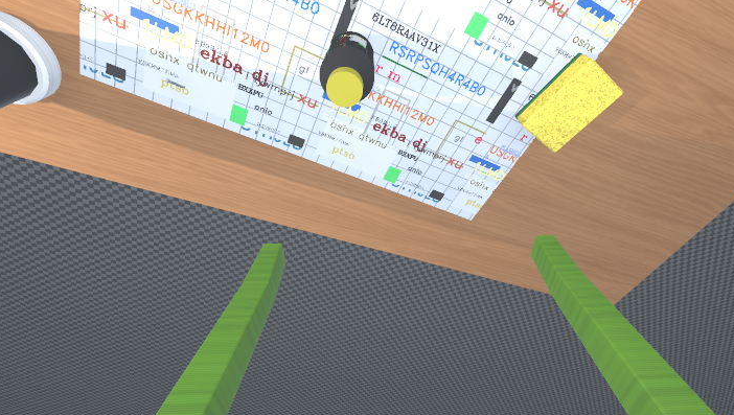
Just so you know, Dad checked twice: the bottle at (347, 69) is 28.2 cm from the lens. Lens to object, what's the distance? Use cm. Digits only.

28.2

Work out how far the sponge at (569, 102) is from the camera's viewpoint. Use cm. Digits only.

36.8

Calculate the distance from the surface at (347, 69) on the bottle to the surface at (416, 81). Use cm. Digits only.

13.1

